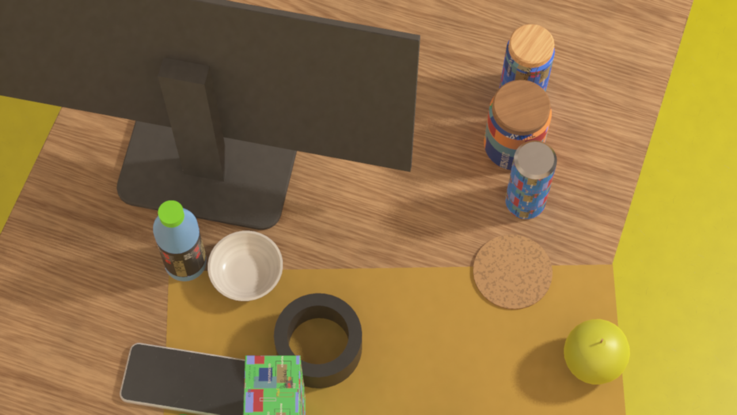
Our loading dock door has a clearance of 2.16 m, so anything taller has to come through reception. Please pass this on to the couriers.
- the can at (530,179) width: 0.05 m
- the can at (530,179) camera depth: 1.86 m
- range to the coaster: 1.95 m
